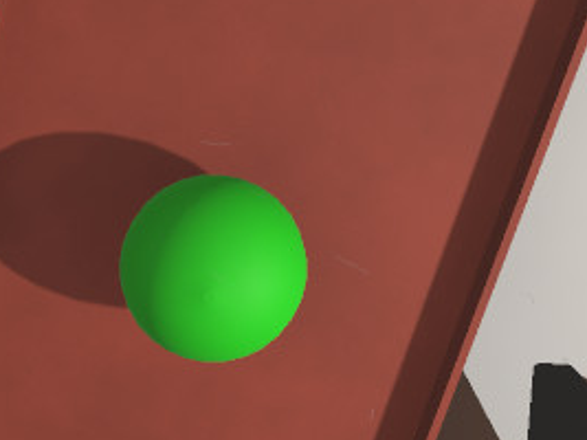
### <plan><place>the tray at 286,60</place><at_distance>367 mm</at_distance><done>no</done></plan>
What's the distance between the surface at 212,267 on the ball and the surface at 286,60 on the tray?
Estimated: 80 mm.

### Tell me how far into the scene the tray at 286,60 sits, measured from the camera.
Estimated at 273 mm.

